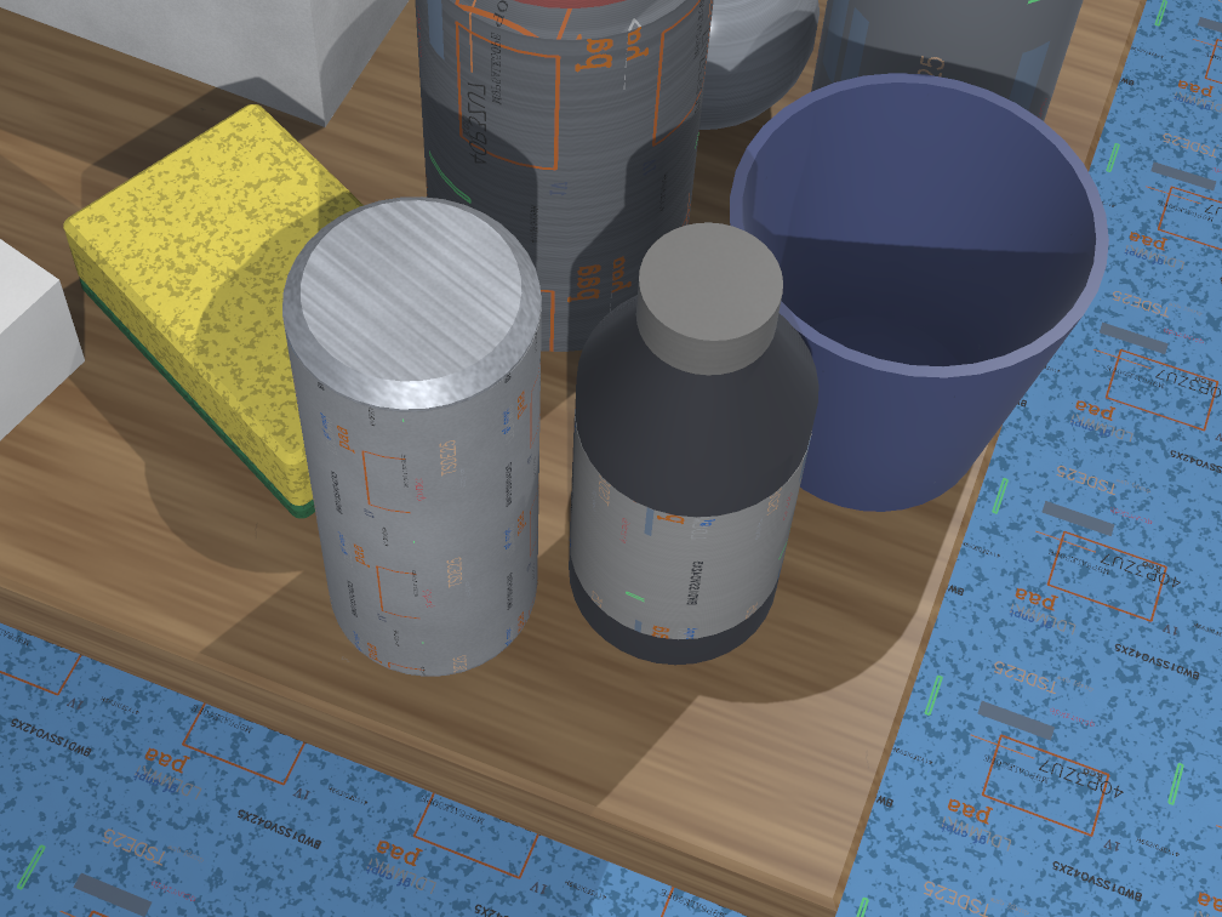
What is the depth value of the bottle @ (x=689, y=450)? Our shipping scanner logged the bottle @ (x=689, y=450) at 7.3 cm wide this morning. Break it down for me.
Real size = 7.3 cm (from the question)
Opposite edges: (573, 437), (807, 449)
Size in the image = sqrt((807 - 573)^2 + (449 - 437)^2) = 234 px
Focal length: about 2120 px
Depth = focal length * real size / size in the image = 2120 * 7.3 / 234 = 66.1 cm
